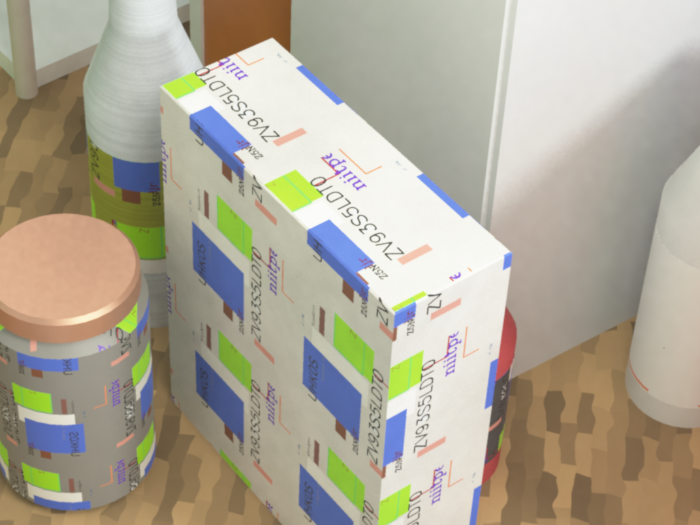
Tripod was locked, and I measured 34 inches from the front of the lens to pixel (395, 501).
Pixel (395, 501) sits 34 inches from the camera.
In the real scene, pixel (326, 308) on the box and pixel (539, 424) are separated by 9 inches, point to point.
